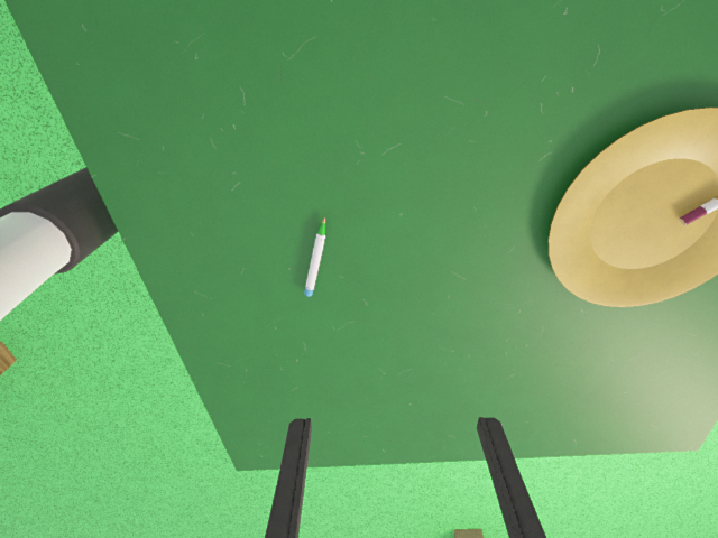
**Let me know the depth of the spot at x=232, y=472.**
The distance between the lens and the spot at x=232, y=472 is 211.3 cm.

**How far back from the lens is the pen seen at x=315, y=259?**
In camera coordinates, the pen seen at x=315, y=259 has a depth of 44.2 cm.

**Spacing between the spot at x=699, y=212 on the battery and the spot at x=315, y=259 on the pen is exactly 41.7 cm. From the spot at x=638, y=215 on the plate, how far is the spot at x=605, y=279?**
The 3D distance between the spot at x=638, y=215 on the plate and the spot at x=605, y=279 comes to 8.2 cm.

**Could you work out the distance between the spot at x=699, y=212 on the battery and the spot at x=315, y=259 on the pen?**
A string stretched from the spot at x=699, y=212 on the battery to the spot at x=315, y=259 on the pen would measure 41.7 cm.

